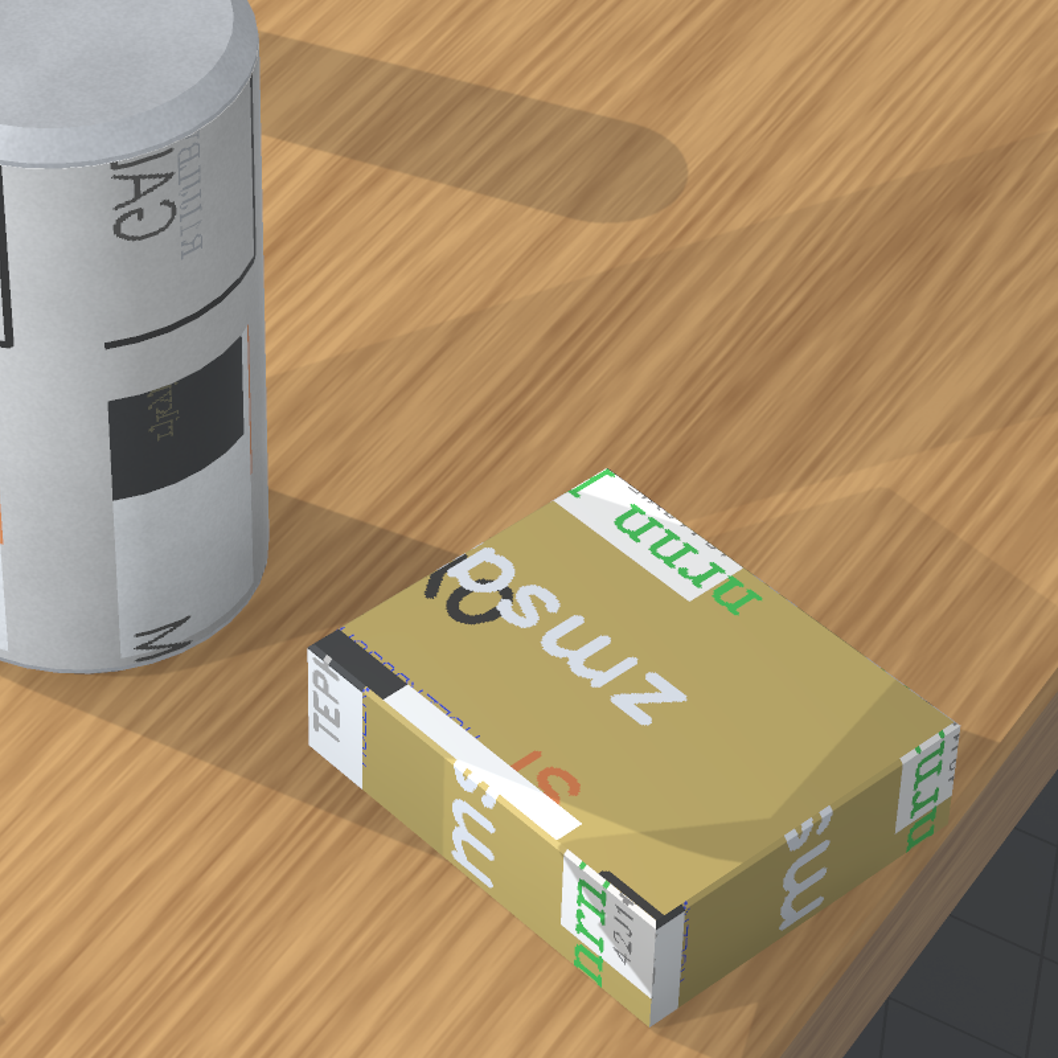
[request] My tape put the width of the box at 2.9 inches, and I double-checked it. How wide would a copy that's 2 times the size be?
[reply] 5.8 inches
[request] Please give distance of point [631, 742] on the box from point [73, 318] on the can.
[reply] 3.8 inches
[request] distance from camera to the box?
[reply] 24 inches
